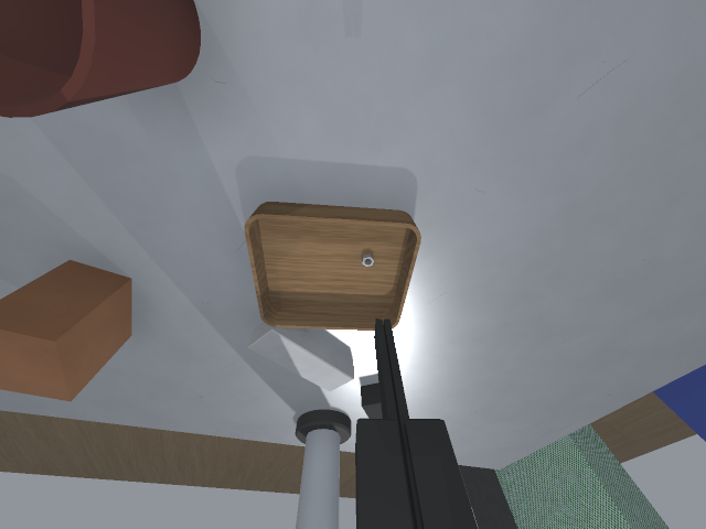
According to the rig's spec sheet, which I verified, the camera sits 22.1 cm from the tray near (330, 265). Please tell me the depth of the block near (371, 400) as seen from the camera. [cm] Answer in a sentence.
That's 32.1 cm.
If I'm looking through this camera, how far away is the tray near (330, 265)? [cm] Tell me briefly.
Depth: 22.1 cm.
